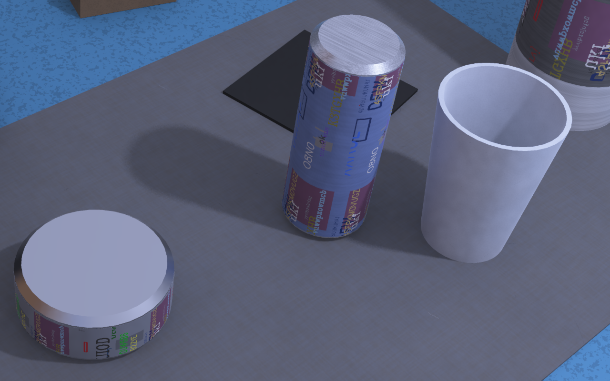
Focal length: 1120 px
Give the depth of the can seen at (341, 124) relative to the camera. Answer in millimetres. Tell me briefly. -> 619 millimetres, roughly.
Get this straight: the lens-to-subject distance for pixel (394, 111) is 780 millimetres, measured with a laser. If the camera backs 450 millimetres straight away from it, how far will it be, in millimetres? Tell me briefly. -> Going by the figure you gave, it's 1230 millimetres.
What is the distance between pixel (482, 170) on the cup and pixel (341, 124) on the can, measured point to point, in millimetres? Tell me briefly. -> 82 millimetres
